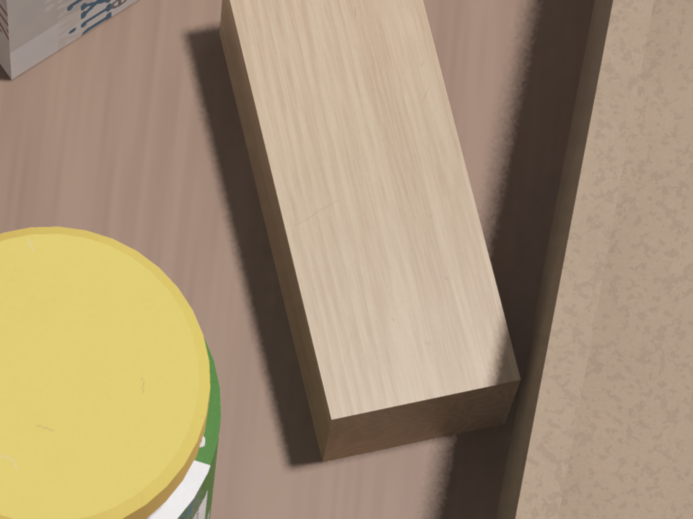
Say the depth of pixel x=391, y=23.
81.6 cm
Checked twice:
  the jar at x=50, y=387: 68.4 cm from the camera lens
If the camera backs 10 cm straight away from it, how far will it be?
78.4 cm
